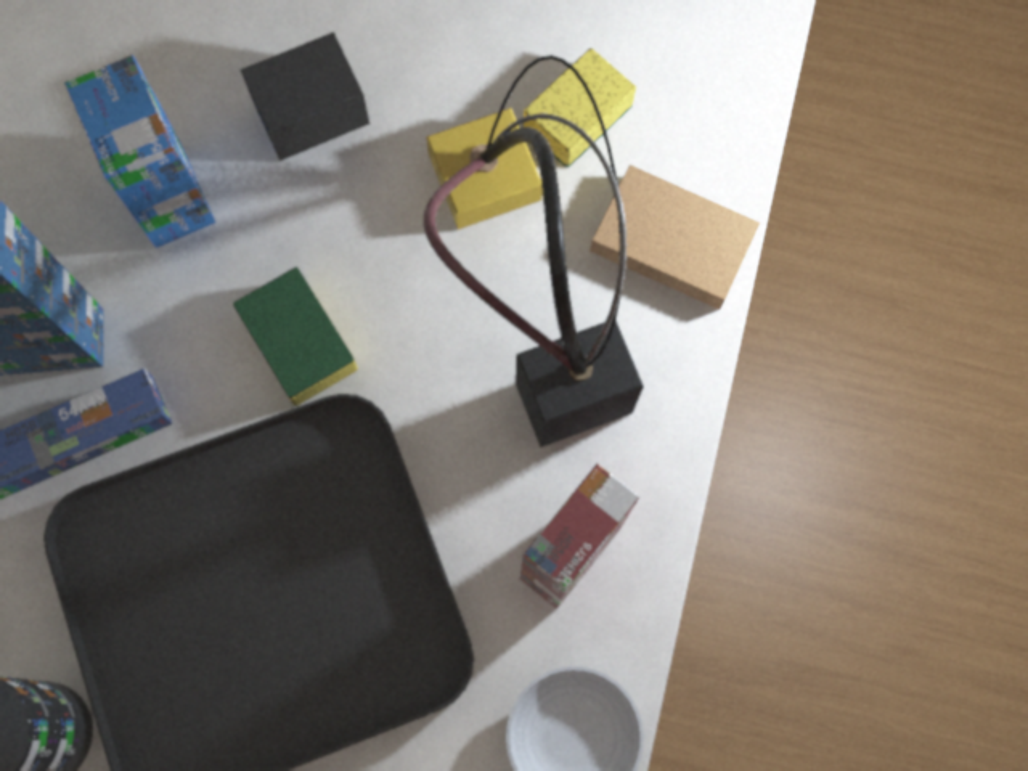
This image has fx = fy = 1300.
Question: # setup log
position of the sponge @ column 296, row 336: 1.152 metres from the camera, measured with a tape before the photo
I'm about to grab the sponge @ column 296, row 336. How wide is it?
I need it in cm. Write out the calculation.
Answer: Depth = 115.2 cm (from the question)
Endpoints: (264, 355), (328, 317)
Size in pixels = √((328 - 264)² + (355 - 317)²) = 74 px
Physical size = depth × size in pixels / focal length = 115.2 × 74 / 1300 = 6.6 cm
